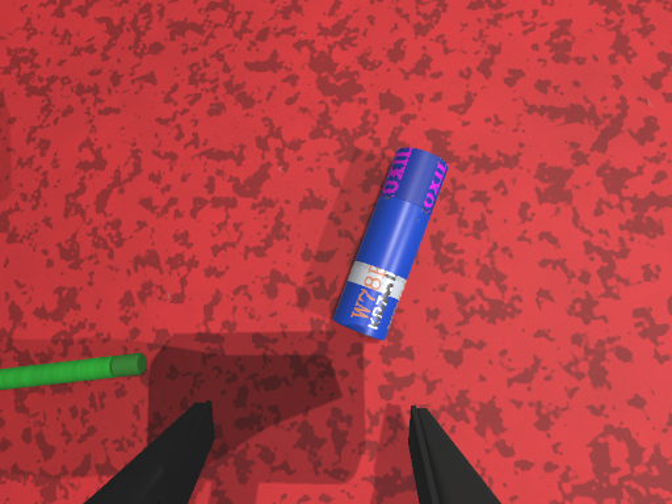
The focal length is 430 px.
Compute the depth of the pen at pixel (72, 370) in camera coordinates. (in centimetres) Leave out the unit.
17.5
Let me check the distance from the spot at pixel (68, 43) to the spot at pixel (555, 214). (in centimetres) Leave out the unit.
23.8
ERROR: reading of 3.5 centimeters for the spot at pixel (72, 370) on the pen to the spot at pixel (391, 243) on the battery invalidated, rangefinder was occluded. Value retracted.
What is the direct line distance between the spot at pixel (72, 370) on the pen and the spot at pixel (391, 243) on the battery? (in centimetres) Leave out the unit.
14
